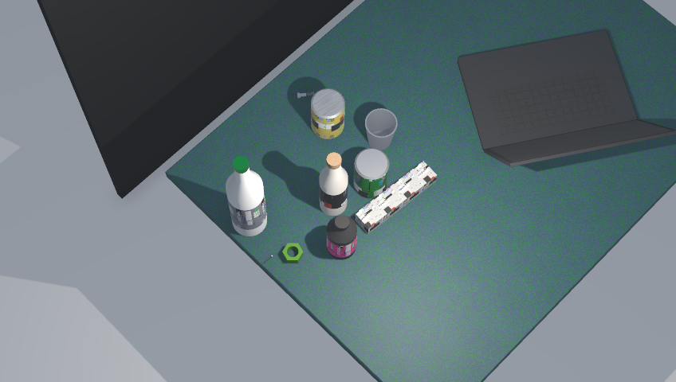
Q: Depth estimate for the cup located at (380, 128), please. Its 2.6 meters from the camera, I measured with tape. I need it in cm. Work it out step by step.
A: Depth = 260.0 cm (from the question)
Answer: 260.0 cm
